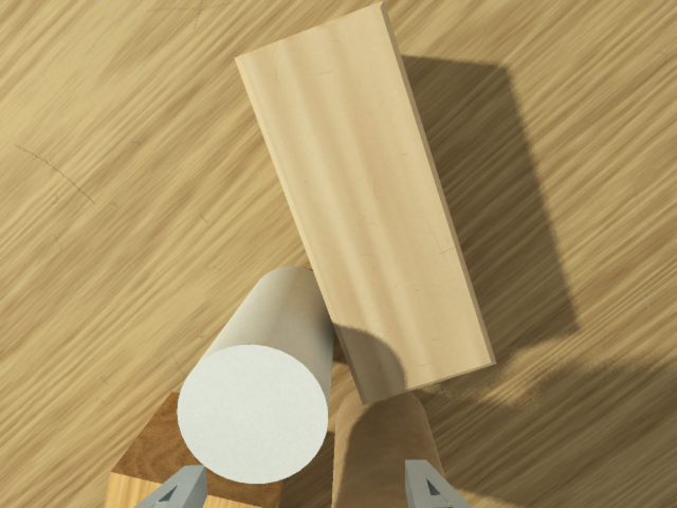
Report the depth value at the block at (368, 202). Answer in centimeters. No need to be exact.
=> 10 cm
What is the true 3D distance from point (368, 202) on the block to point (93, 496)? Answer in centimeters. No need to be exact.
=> 14 cm
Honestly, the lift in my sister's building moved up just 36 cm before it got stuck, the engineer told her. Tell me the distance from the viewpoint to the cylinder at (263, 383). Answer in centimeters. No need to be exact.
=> 9 cm
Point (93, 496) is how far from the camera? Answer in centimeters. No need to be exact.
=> 16 cm
